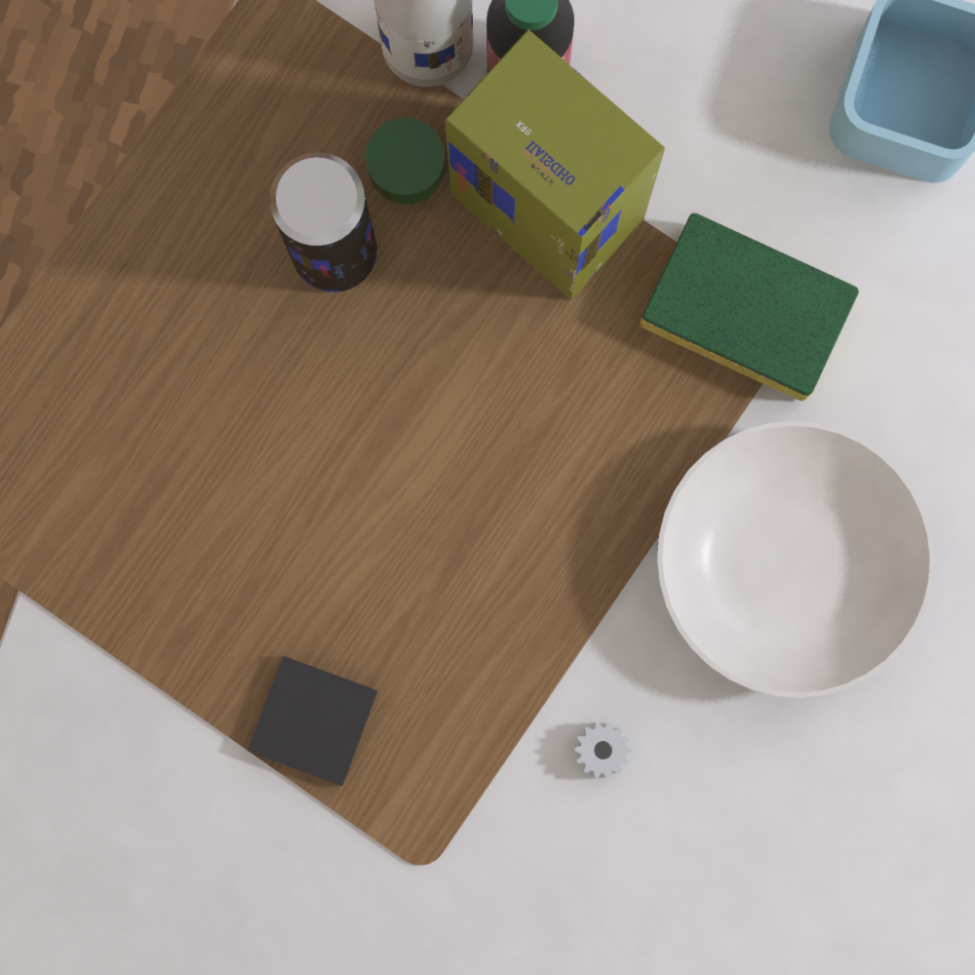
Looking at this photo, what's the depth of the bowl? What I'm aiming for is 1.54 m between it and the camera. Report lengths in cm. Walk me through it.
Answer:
True size ≈ 16.3 cm
Edges: (698, 461), (894, 657)
Apparent size = √((894 - 698)² + (657 - 461)²) = 277 px
Focal length ≈ 2080 px
Depth = focal length · true size / apparent size = 2080 · 16.3 / 277 = 122.4 cm
